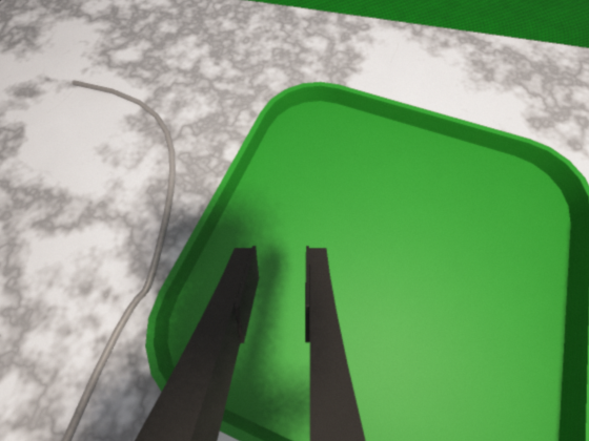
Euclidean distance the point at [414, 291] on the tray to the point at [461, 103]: 17.2 cm
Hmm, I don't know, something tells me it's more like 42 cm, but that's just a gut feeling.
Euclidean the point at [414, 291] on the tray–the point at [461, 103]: 17.2 cm
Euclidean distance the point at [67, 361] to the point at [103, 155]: 15.1 cm
